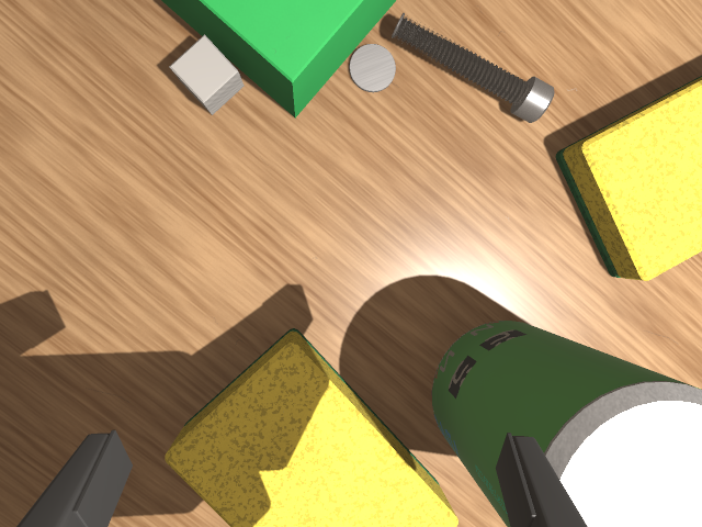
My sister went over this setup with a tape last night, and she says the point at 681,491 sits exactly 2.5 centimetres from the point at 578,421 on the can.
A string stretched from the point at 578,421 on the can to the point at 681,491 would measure 2.5 centimetres.
